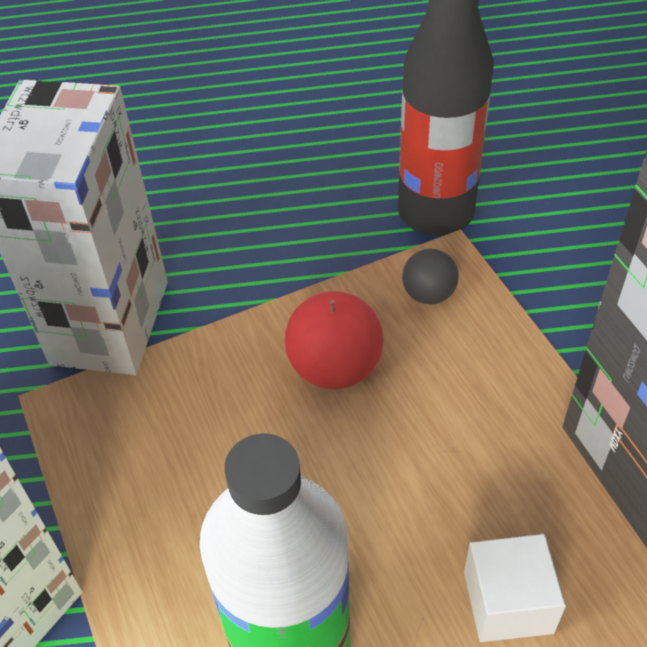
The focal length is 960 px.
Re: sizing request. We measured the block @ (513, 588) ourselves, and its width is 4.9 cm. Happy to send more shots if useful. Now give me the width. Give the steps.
True size = 4.9 cm (as stated)
So the width is 4.9 cm.
